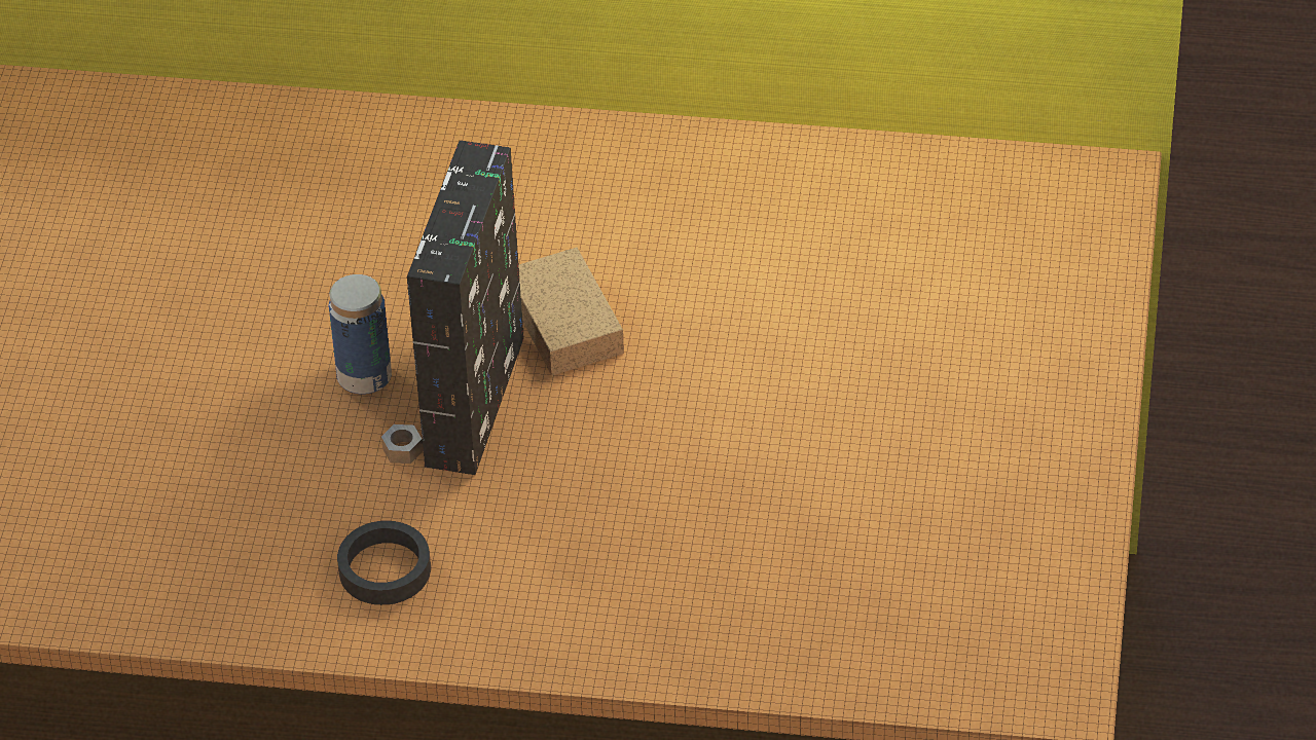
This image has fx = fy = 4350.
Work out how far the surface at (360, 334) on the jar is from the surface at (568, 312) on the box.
~0.8ft
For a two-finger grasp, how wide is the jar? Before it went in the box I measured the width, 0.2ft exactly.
From what you told me, 0.2ft.
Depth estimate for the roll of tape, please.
The depth is 15.4ft.
